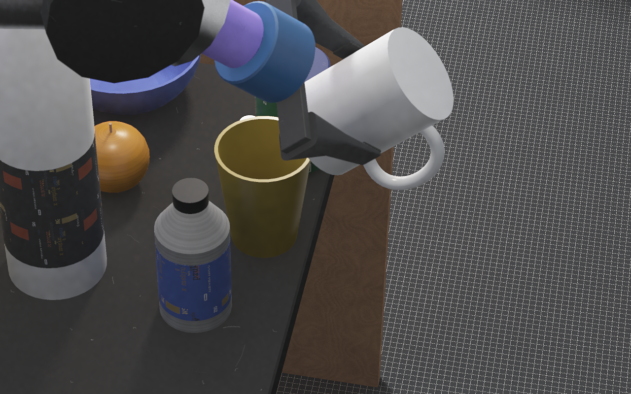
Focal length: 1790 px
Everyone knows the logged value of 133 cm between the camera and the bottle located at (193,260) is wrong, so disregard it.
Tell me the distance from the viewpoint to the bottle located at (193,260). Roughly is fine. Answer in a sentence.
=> In camera coordinates, the bottle located at (193,260) has a depth of 149 cm.
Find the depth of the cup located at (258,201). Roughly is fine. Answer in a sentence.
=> The camera sees the cup located at (258,201) at a depth of 156 cm.
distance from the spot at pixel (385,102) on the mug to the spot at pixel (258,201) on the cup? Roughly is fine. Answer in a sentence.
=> The direct distance between the spot at pixel (385,102) on the mug and the spot at pixel (258,201) on the cup works out to 33 cm.
